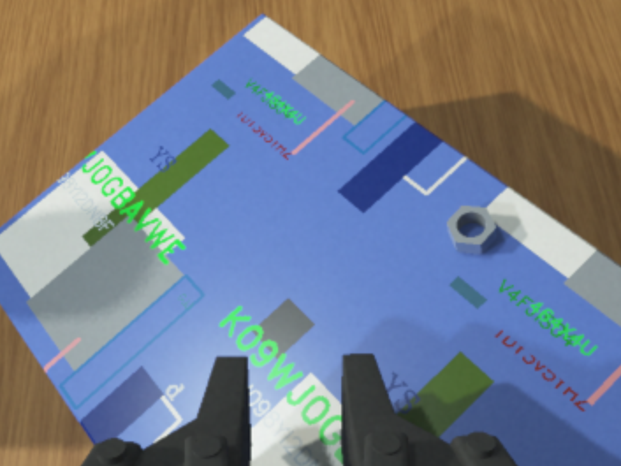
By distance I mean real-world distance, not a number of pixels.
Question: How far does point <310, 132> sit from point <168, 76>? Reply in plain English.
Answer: Roughly 5 inches in a straight line.

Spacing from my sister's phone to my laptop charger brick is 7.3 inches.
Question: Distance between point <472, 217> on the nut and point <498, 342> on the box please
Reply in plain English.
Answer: I'd say 1.2 inches.

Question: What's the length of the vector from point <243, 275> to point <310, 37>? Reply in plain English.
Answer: approx 5.7 inches

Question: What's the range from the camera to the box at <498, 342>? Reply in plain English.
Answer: It's roughly 6.4 inches from the lens.

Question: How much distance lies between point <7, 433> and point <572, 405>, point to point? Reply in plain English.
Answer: About 7.1 inches.

